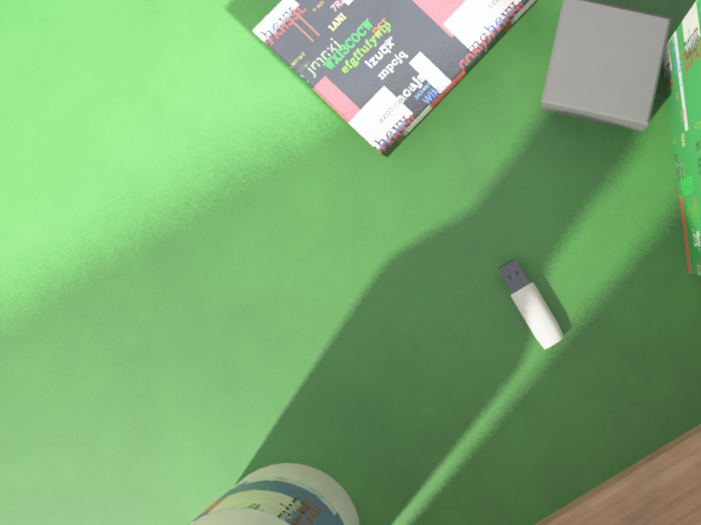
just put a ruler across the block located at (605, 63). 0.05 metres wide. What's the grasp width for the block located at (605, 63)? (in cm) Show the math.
Real span ≈ 5.0 cm (your figure)
There's nothing to calculate: the width is 5.0 cm.
